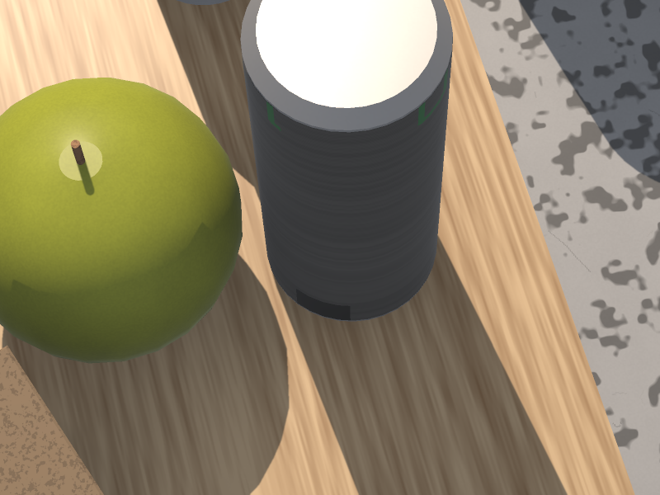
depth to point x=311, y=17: 461 mm.
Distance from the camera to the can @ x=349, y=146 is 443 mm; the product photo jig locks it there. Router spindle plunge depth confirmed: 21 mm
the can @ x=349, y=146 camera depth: 443 mm.
